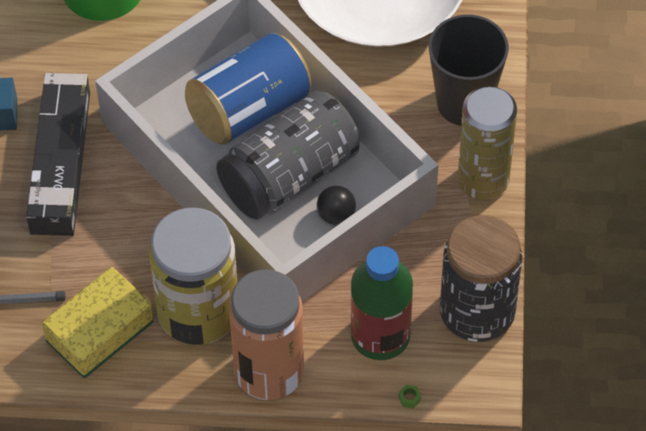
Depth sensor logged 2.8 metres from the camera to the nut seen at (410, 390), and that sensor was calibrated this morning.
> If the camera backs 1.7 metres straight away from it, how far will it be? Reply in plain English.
That would be 4.5 metres.
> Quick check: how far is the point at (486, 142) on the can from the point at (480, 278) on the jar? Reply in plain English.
In the real scene, the point at (486, 142) on the can and the point at (480, 278) on the jar are separated by 0.2 metres, point to point.
